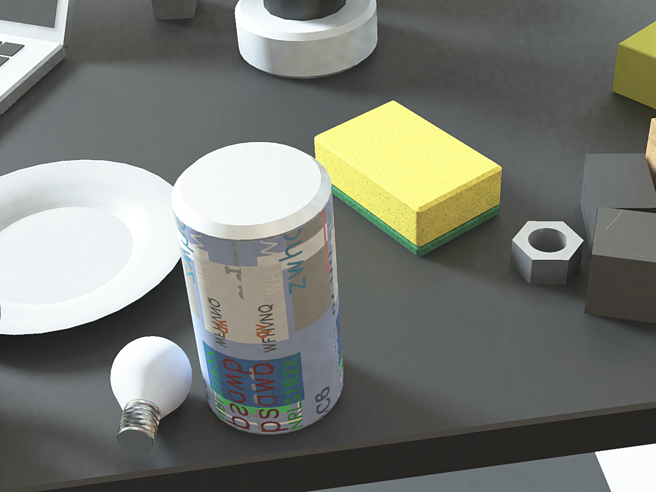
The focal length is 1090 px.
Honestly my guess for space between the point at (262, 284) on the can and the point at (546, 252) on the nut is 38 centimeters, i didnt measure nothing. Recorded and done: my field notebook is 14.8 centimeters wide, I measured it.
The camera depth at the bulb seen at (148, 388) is 48.7 centimeters.
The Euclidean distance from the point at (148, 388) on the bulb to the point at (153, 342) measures 2.3 centimeters.
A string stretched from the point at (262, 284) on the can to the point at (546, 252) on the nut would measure 18.8 centimeters.
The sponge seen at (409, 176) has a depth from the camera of 59.5 centimeters.
